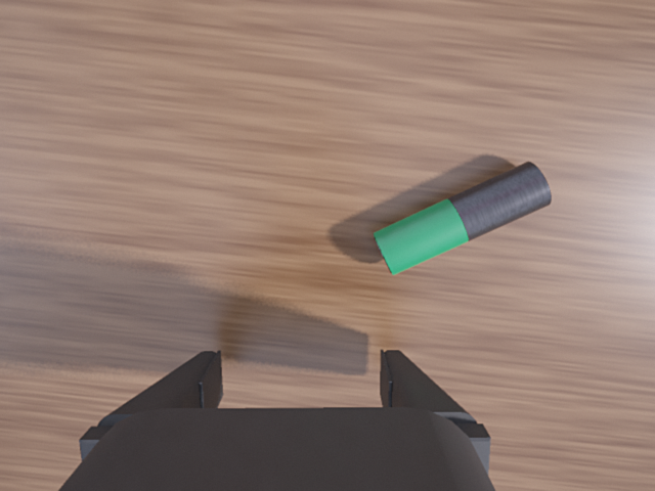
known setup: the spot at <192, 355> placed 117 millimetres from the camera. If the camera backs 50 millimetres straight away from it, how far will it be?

167 millimetres

